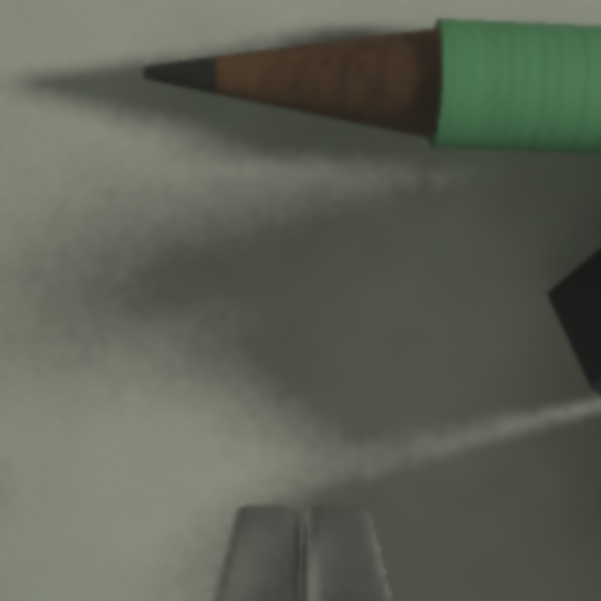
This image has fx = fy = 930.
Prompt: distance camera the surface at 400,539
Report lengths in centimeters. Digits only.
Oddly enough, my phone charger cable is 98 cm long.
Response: 16.7

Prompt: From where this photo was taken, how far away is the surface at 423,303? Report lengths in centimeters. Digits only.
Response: 14.5

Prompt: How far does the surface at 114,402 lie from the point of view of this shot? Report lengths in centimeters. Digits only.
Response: 15.4

